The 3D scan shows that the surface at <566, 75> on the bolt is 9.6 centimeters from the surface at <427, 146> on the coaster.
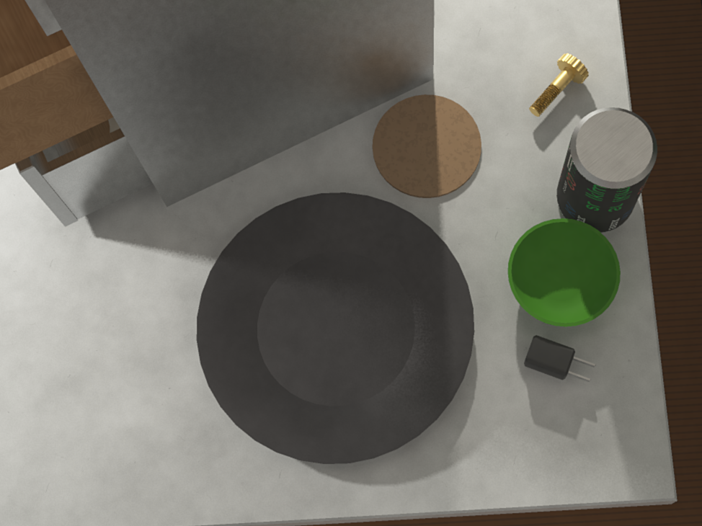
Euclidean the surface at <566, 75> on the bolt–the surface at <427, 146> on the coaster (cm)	9.6
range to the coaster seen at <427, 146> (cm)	82.9
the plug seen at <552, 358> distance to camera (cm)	77.5
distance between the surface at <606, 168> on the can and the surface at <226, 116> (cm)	21.1
